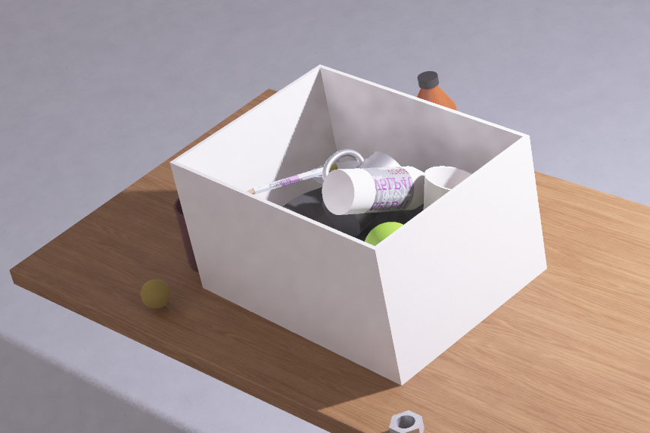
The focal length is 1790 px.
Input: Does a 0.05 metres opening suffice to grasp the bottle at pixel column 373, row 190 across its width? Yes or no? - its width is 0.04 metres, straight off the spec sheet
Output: Yes.
